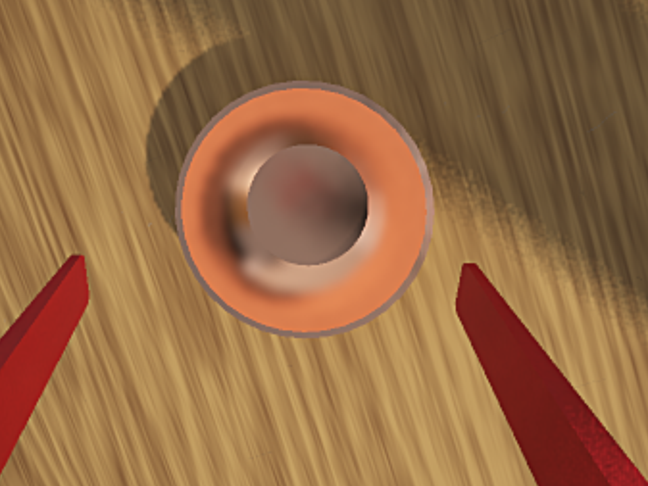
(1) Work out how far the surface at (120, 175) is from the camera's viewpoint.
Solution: 281 mm.
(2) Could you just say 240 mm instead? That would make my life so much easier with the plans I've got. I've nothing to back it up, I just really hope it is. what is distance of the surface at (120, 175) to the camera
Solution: 281 mm.
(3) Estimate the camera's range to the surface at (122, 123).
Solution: 276 mm.
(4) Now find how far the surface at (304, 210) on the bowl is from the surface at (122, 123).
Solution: 99 mm.
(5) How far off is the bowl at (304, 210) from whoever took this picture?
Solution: 274 mm.
